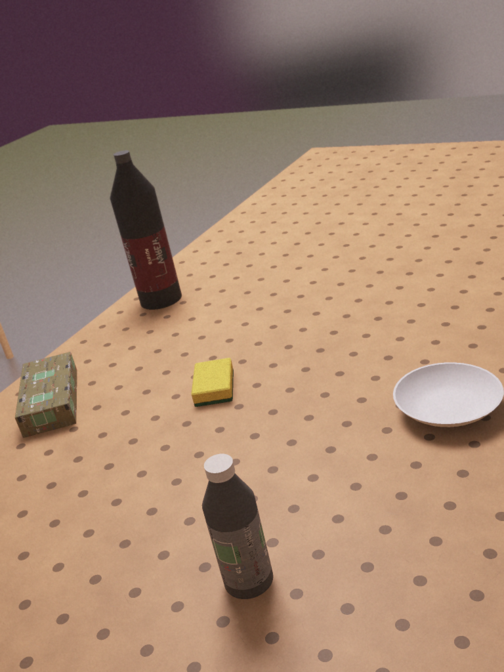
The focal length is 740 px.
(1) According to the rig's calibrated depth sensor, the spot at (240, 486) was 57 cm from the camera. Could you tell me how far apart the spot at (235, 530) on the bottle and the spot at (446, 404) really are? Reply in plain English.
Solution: Straight line: 31.3 cm.
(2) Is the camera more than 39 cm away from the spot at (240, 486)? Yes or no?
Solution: yes
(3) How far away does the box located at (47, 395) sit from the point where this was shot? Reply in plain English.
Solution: The depth is 89.5 cm.
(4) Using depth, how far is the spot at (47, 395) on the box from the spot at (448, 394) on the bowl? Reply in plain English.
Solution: Straight line: 47.2 cm.
